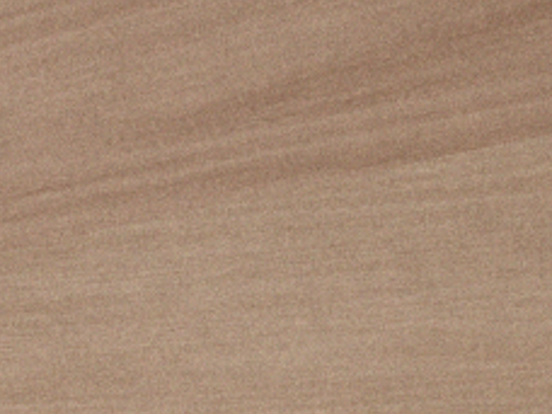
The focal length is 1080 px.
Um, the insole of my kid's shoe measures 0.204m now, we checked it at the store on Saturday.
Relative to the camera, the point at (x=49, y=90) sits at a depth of 0.173m.
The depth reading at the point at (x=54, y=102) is 0.174m.
